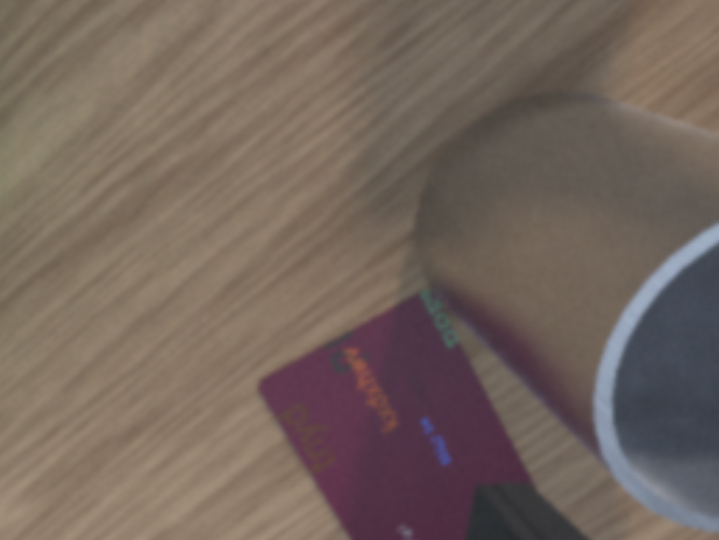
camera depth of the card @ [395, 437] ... 31.5 centimetres
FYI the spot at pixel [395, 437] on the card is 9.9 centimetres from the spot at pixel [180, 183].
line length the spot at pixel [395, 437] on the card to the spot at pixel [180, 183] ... 9.9 centimetres
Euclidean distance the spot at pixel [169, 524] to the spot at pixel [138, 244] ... 8.9 centimetres
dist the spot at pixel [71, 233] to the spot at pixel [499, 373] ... 12.7 centimetres
